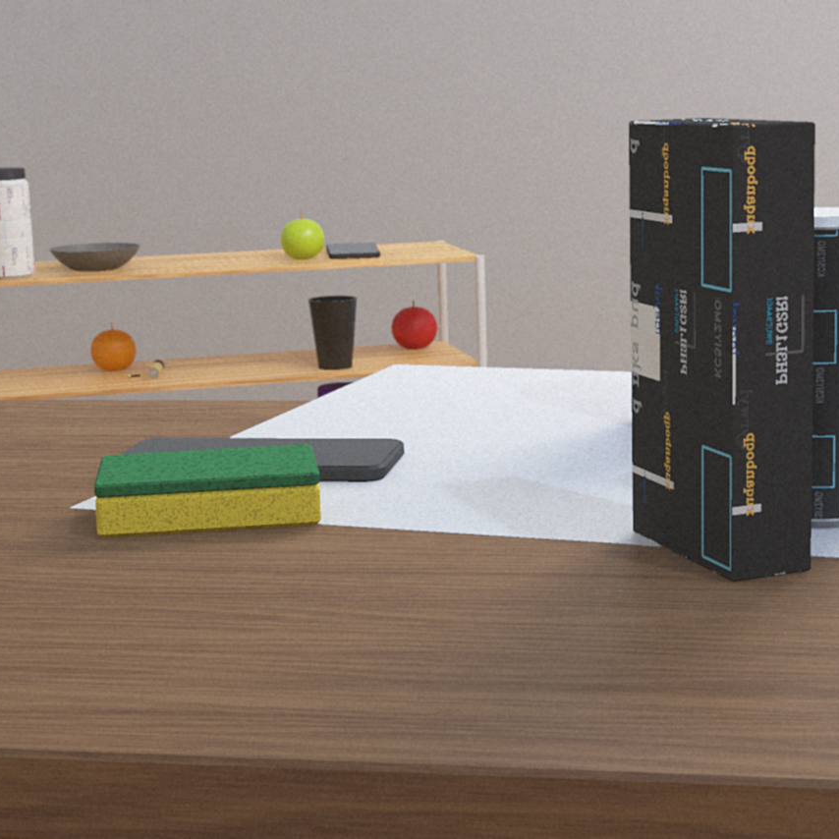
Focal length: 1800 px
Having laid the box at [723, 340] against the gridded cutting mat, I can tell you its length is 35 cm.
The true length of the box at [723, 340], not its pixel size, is 35 cm.
